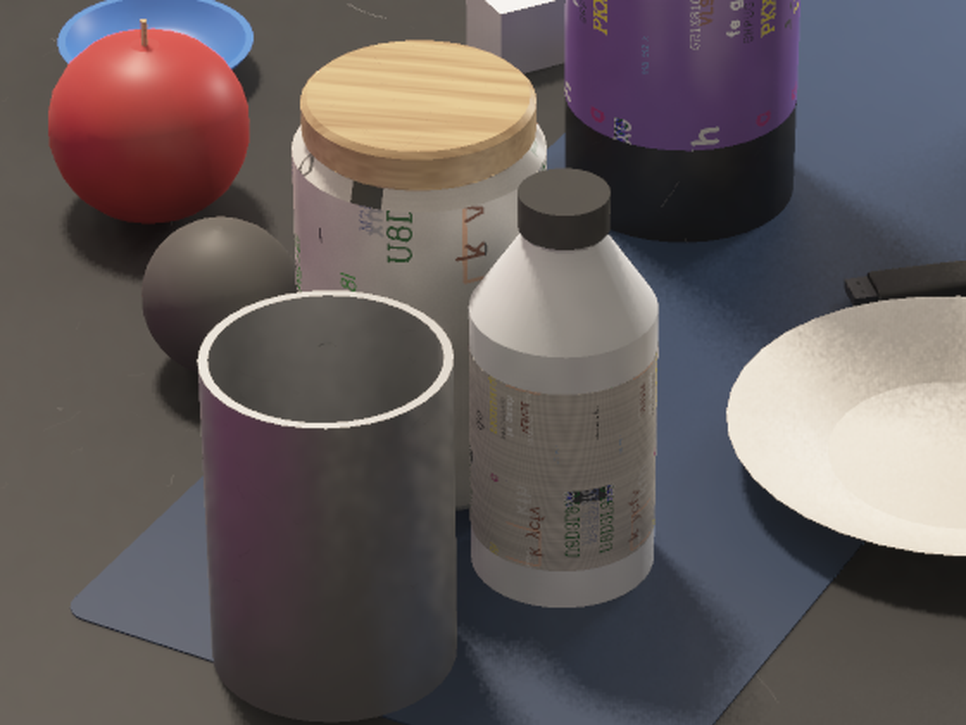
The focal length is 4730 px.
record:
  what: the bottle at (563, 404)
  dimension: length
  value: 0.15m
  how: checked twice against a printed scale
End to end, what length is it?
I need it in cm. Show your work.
Actual size ≈ 15.0 cm (as stated)
Answer: 15.0 cm
